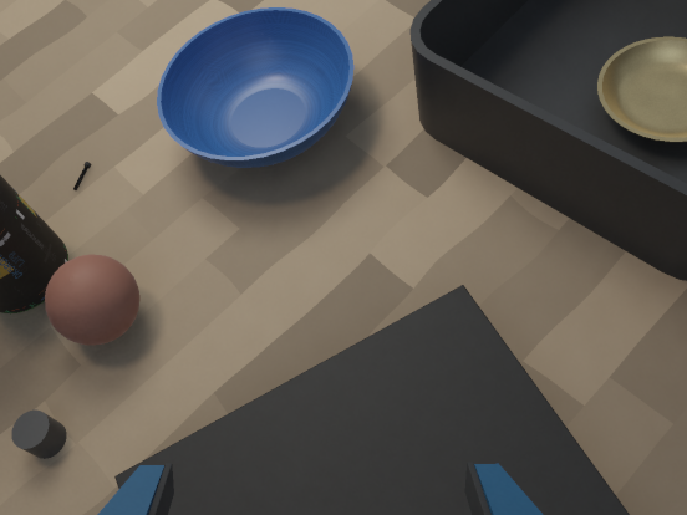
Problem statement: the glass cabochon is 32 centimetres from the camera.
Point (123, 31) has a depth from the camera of 62 centimetres.
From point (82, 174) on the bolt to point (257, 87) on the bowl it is 15 centimetres.
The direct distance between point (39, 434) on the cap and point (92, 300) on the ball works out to 8 centimetres.
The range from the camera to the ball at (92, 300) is 43 centimetres.
